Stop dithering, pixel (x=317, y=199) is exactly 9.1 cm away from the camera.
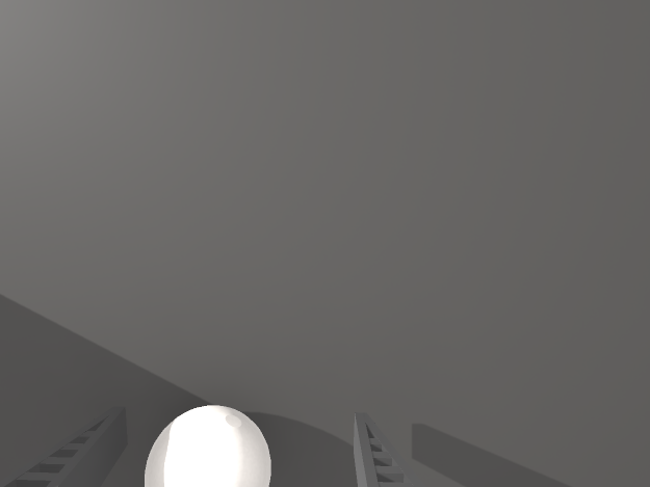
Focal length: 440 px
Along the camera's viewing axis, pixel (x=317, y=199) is 9.1 cm out.
